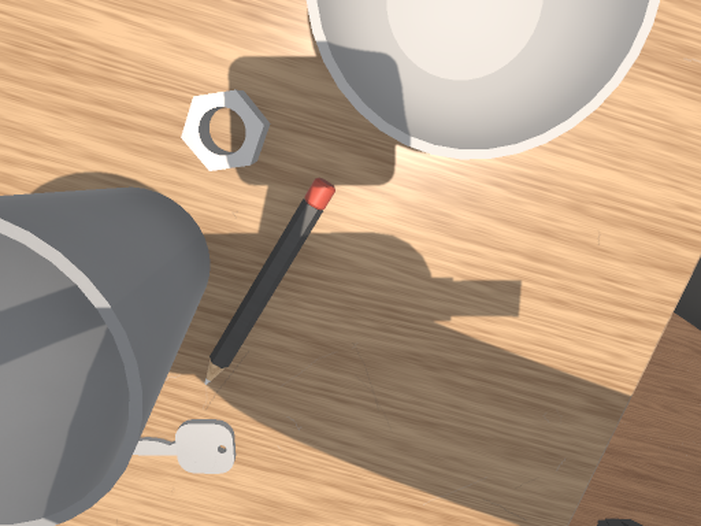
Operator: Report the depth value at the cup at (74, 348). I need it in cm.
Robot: 19.9 centimetres from the camera.
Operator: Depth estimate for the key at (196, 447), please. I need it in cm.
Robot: I'd say 23.9 centimetres.
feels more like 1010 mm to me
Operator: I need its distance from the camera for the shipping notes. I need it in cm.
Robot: Maybe 23.9 centimetres.
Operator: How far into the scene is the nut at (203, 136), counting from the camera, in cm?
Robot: I'd say 19.6 centimetres.
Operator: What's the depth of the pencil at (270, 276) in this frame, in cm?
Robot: Somewhere near 21.1 centimetres.
